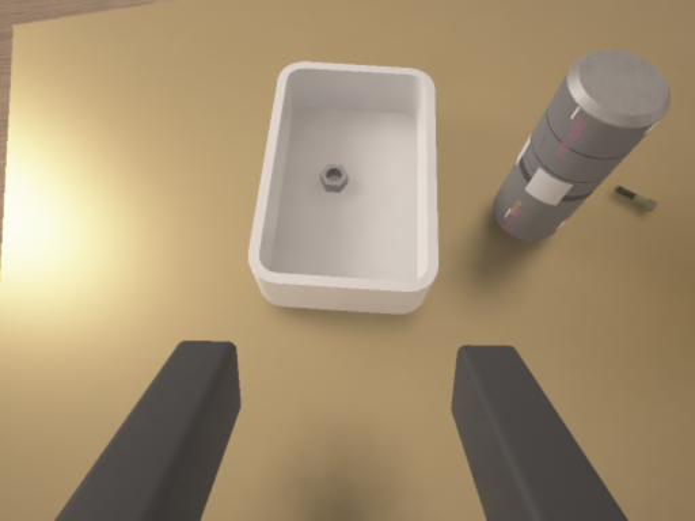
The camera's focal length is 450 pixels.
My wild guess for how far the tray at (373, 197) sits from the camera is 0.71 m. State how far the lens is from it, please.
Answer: about 0.355 m
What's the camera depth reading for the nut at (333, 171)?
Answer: about 0.357 m
